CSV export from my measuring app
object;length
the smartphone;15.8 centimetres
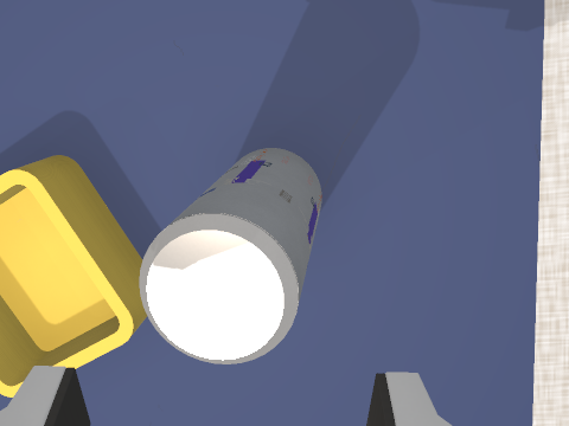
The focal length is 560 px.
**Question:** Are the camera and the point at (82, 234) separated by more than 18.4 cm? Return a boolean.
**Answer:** true

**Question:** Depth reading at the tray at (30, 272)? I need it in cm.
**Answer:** Along the camera's viewing axis, the tray at (30, 272) is 33.4 cm out.

